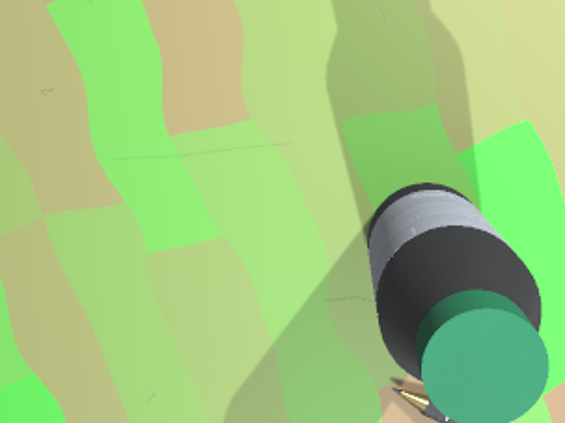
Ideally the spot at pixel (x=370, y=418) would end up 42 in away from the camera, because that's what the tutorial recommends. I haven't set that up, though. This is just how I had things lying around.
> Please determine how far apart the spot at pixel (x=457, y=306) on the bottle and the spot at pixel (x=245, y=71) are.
5.4 in
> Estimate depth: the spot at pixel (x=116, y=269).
11.3 in
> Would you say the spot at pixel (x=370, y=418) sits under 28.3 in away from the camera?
yes
